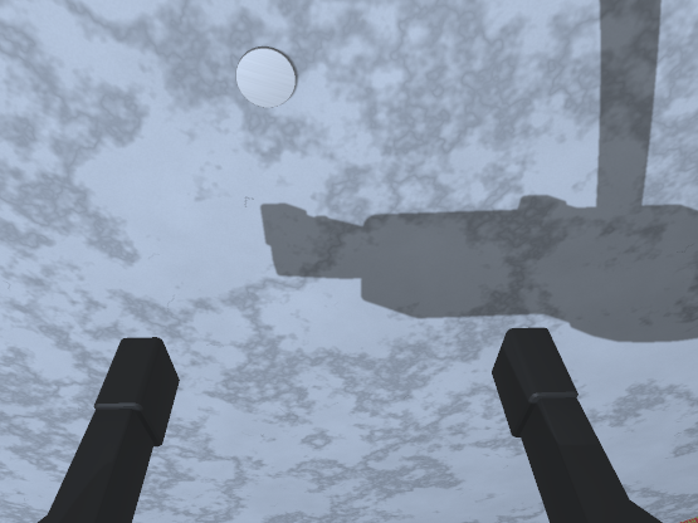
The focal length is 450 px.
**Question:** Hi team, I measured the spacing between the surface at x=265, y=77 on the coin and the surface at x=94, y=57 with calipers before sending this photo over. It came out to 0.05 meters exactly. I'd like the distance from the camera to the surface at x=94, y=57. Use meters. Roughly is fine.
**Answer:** 0.13 meters.

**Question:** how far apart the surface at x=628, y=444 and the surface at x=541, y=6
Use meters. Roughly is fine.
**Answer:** It comes to 0.31 meters.

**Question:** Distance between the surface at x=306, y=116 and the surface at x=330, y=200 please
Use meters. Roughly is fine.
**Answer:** Straight line: 0.03 meters.

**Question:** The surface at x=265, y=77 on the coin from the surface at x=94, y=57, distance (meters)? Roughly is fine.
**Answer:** Straight line: 0.05 meters.

